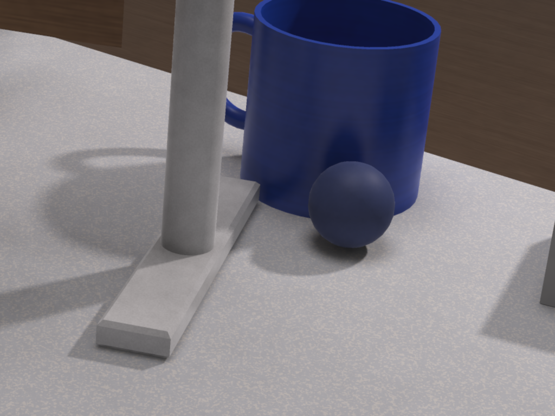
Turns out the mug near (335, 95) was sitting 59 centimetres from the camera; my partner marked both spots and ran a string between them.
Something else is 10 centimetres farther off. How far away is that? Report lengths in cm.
69 centimetres
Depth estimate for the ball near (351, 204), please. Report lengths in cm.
about 57 centimetres
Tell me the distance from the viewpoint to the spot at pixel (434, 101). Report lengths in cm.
about 296.1 centimetres
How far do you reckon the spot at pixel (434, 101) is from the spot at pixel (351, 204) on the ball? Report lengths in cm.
about 241.8 centimetres
